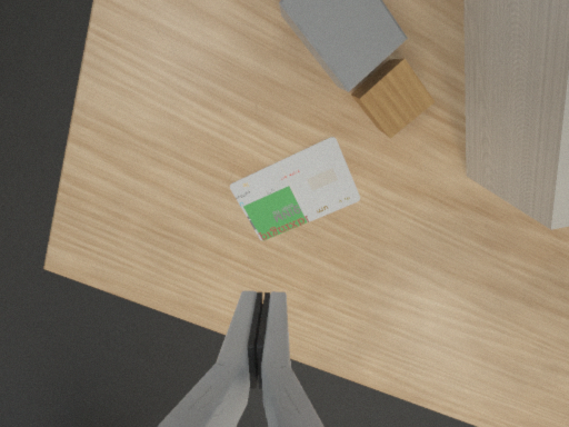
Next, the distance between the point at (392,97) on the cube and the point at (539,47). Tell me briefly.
Somewhere around 66 millimeters.

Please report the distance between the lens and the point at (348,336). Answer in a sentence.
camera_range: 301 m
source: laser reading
I think there's been a mix-up: it looks like 301 millimeters, not 301 m.

